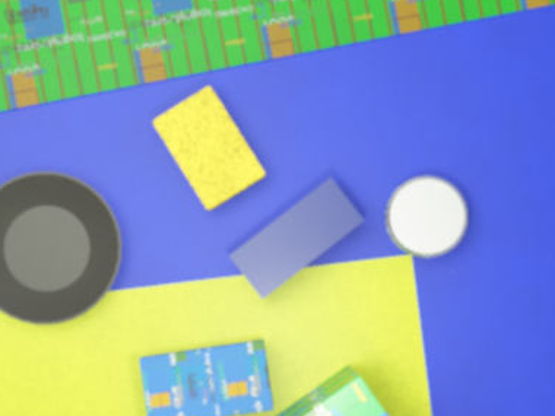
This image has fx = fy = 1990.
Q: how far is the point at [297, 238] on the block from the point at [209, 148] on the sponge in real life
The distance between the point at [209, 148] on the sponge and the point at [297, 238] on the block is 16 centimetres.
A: It comes to 16 centimetres.
